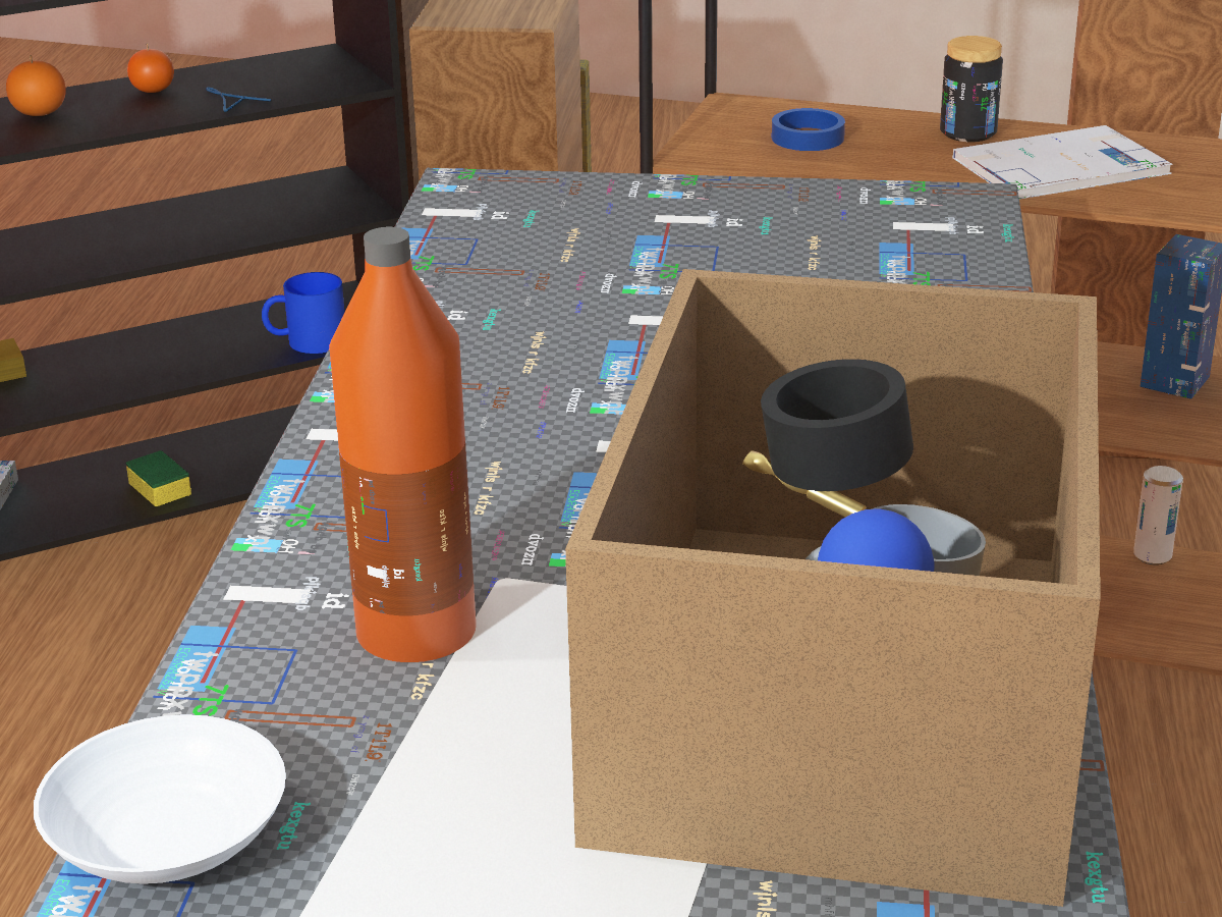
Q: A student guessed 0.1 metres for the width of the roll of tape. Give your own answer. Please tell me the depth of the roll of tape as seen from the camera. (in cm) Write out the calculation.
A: Physical span ≈ 9.4 cm
Edges: (767, 437), (909, 413)
Span in the image = √((909 − 767)² + (437 − 413)²) = 144 px
Focal length ≈ 2020 px
Depth = focal length × physical span ÷ span in the image = 2020 × 9.4 ÷ 144 = 131.9 cm
